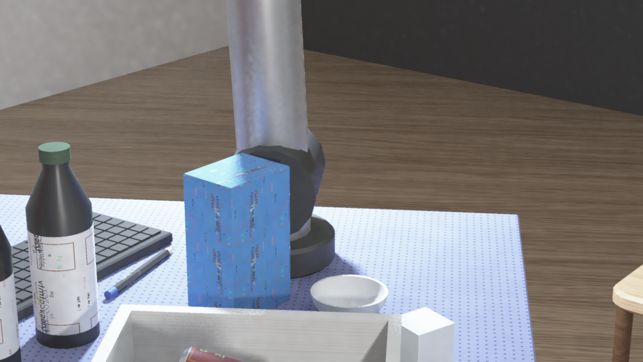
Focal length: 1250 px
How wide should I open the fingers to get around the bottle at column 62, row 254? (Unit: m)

Around 0.06m

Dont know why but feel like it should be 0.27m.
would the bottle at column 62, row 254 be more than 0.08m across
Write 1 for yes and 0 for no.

0

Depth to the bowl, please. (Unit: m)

Around 1.33m

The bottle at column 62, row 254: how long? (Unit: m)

Around 0.21m

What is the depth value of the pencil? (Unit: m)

Around 1.39m

